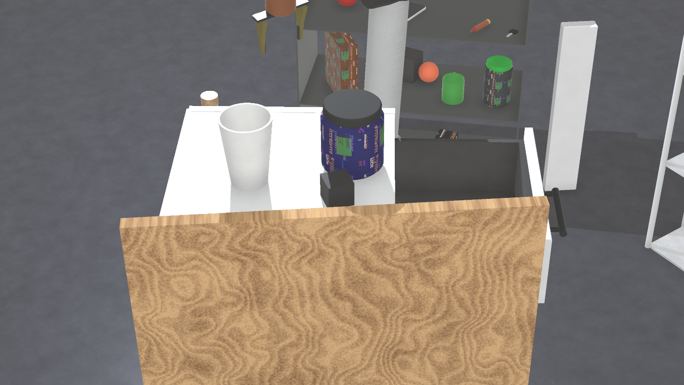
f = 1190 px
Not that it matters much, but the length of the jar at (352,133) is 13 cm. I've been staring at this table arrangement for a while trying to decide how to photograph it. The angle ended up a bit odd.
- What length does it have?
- The answer is 13 cm.
